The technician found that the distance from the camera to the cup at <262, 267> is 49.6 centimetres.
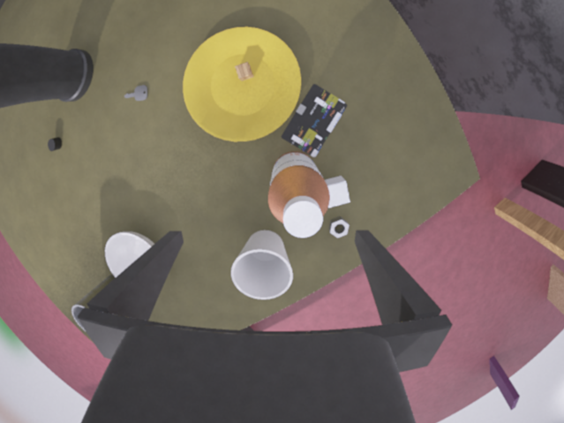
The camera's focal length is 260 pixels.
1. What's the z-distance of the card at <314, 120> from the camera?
About 41.6 centimetres.
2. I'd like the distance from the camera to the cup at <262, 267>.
49.6 centimetres.
